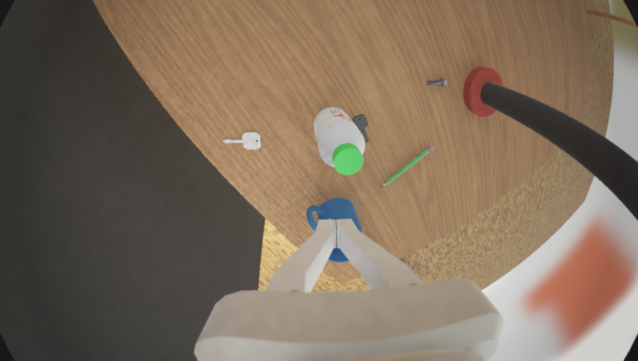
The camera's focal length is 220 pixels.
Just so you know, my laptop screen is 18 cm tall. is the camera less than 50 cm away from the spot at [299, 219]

Yes

